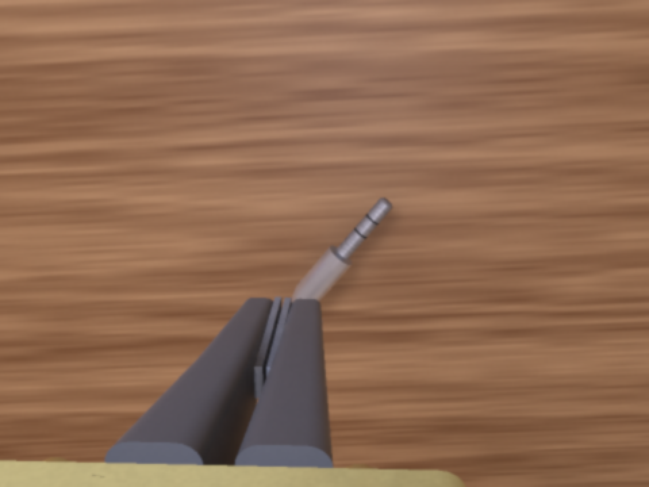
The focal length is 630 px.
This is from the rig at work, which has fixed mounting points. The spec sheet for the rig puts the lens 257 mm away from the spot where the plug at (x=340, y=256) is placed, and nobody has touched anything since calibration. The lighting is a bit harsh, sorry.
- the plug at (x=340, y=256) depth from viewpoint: 257 mm
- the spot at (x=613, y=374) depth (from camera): 280 mm
